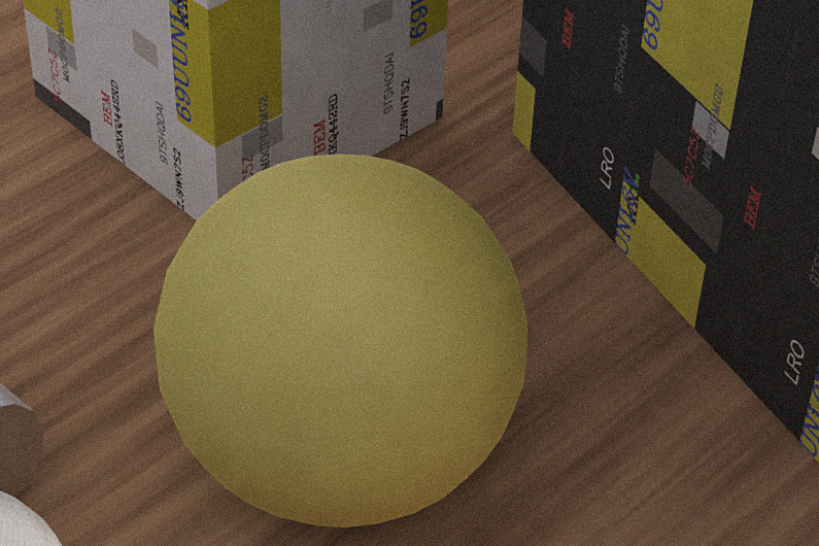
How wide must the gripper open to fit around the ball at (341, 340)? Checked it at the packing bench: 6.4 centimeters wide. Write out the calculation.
Physical size ~ 6.4 cm (your figure)
Answer: 6.4 cm
